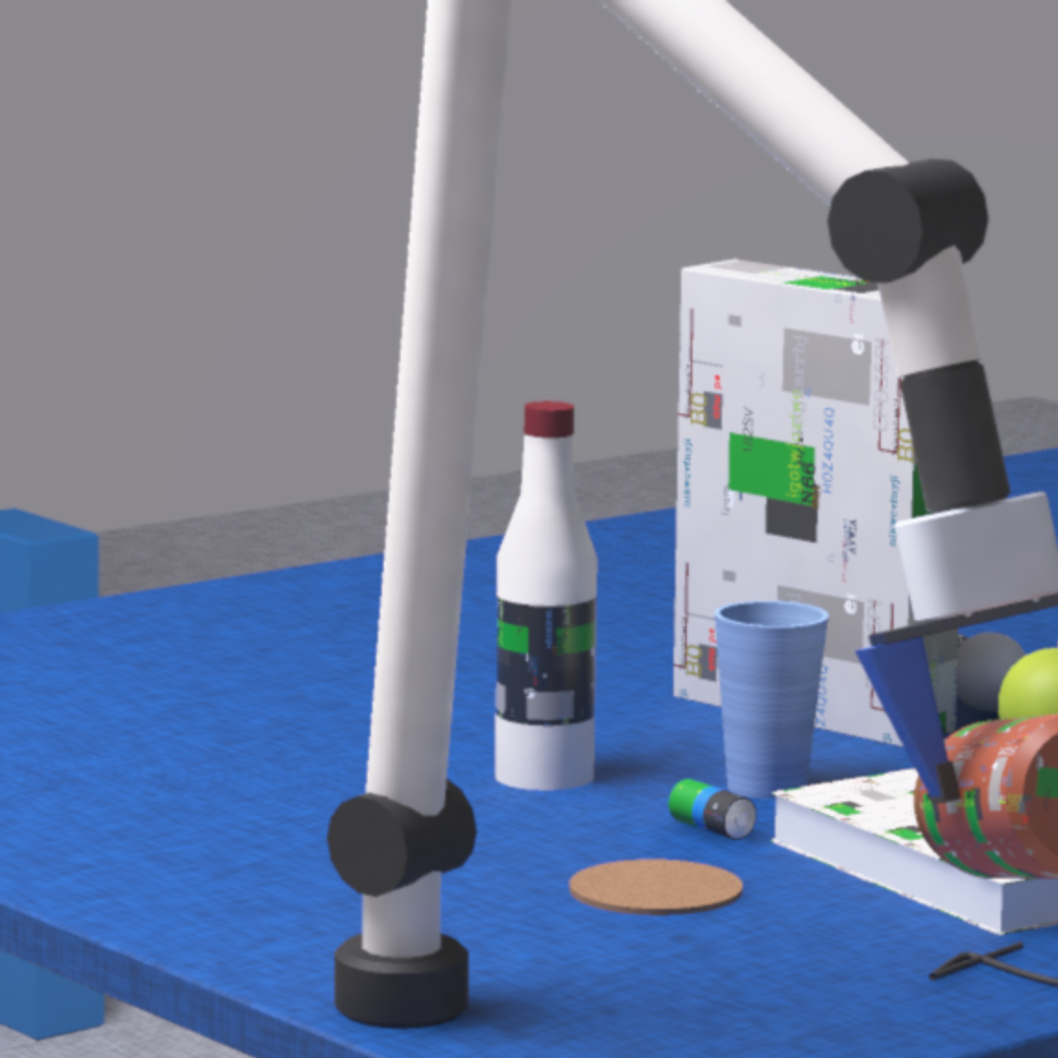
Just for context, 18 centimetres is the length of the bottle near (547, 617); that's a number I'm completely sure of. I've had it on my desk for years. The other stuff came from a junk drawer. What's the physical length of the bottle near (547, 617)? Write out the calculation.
Real span ~ 18.0 cm (from the question)
No estimate is needed, so the answer is 18.0 cm.
